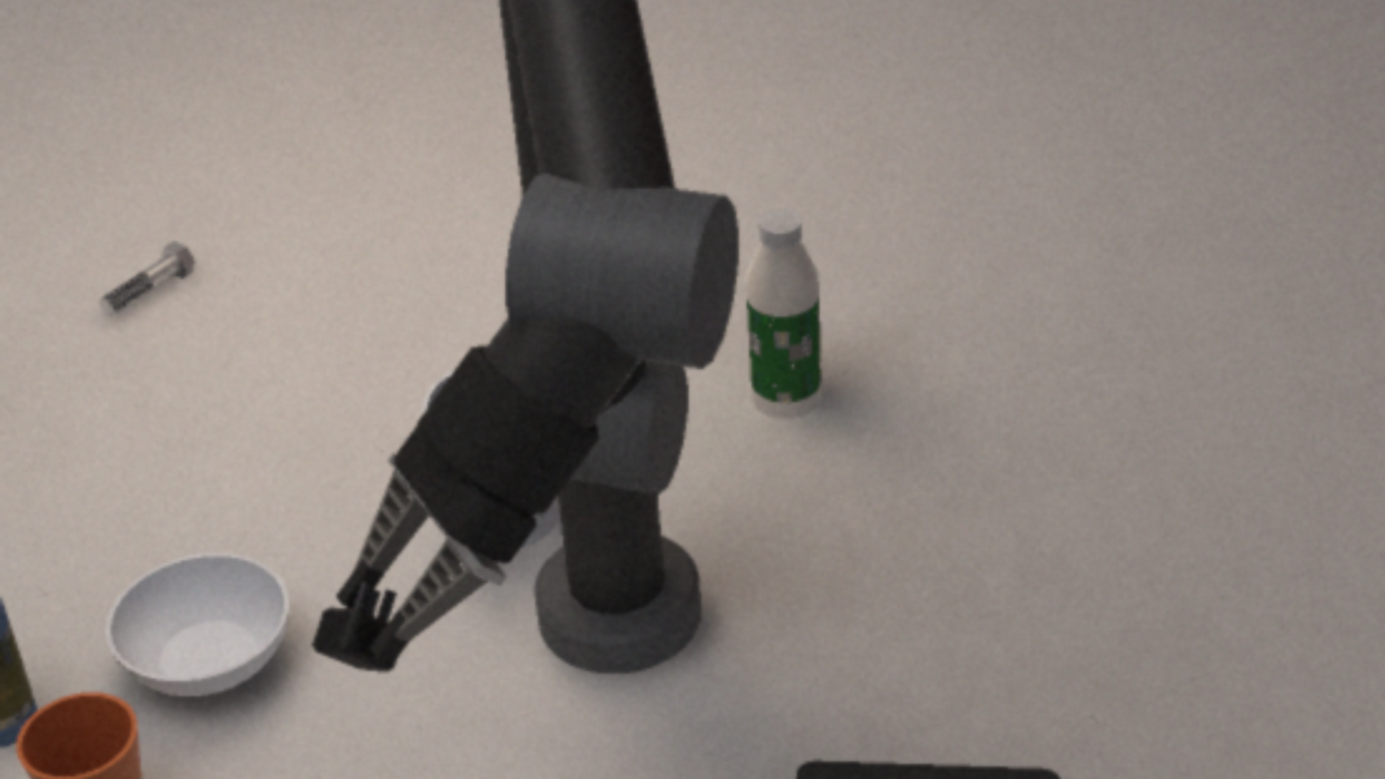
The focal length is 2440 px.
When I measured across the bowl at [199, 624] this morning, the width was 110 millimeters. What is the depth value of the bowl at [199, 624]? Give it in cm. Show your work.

Actual span ≈ 11.0 cm (from the question)
Endpoints: (106, 624), (285, 624)
Apparent span = 285 - 106 = 179 px
Depth = focal length · actual span / apparent span = 2440 · 11.0 / 179 = 149.9 cm
